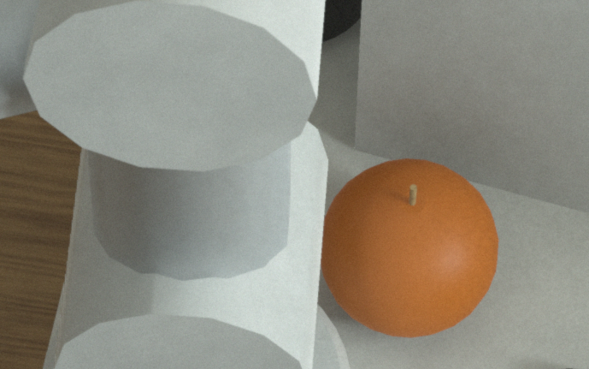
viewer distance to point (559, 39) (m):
1.219
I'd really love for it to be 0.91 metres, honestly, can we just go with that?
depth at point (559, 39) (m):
1.219
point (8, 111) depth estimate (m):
1.015
